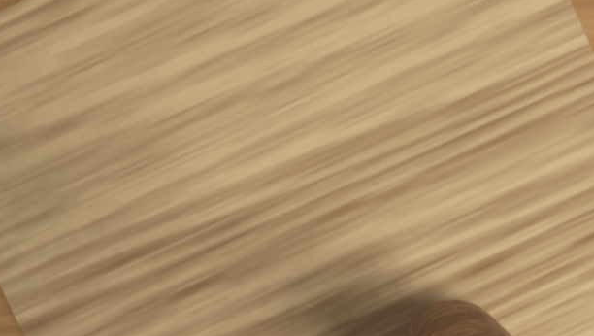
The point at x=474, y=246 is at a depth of 23.7 cm.
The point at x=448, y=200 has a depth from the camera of 23.8 cm.
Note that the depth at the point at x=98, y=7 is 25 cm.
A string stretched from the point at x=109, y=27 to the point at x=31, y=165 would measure 6.7 cm.
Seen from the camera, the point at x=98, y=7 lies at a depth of 25 cm.
